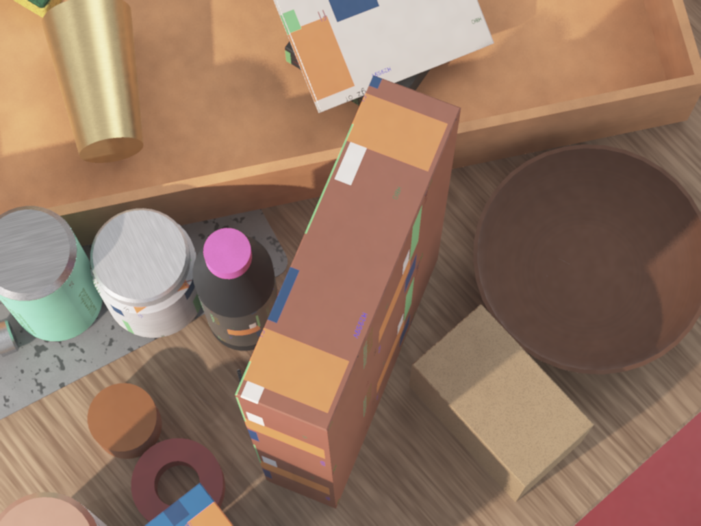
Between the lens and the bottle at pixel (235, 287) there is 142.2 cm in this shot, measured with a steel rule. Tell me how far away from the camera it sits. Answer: 142.2 cm
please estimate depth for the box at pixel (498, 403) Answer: approximately 148.3 cm
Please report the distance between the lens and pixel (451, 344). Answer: approximately 149.8 cm
